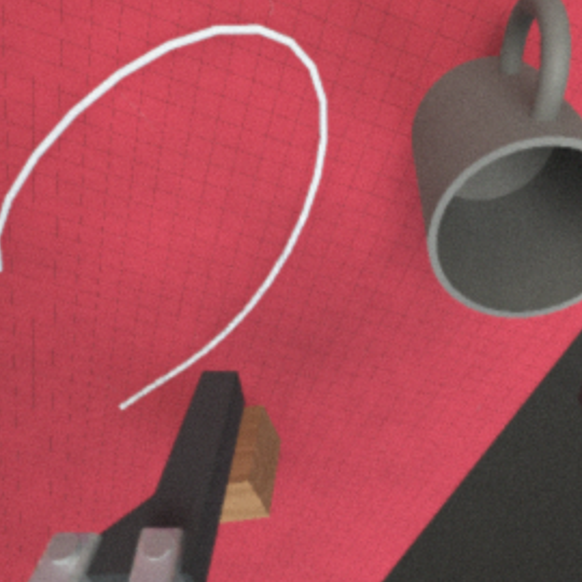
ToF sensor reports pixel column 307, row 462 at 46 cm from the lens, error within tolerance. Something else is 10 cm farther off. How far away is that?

56 cm

